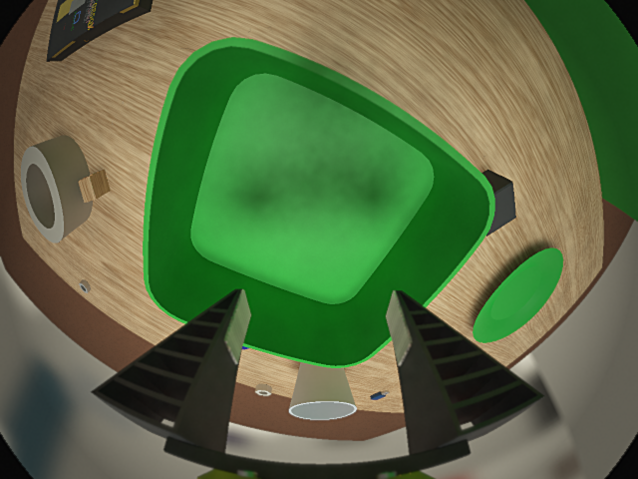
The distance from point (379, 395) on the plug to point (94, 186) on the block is 53.7 cm.
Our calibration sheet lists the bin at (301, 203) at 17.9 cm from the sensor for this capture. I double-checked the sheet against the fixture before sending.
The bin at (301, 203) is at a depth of 17.9 cm.
